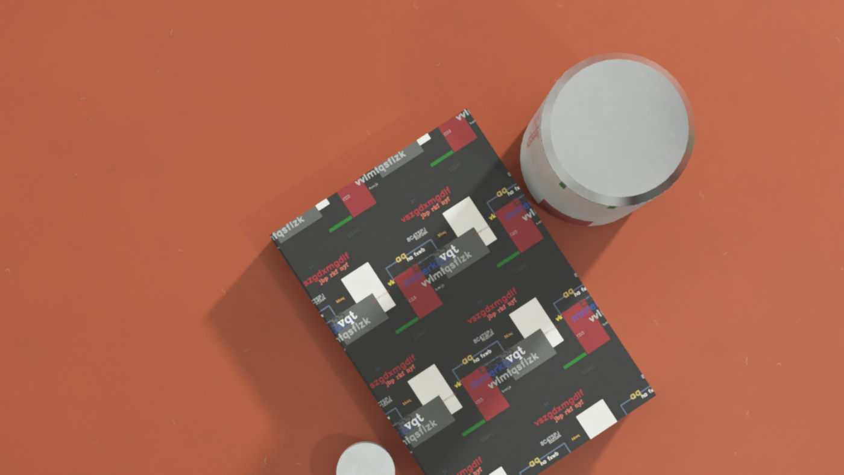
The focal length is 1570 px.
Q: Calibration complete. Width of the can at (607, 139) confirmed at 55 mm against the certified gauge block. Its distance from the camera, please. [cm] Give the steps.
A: Physical size ≈ 5.5 cm, as given
Opposite edges: (545, 99), (672, 184)
Size in pixels = √((672 − 545)² + (184 − 99)²) = 153 px
Depth = focal length × physical size ÷ size in pixels = 1570 × 5.5 ÷ 153 = 56.4 cm
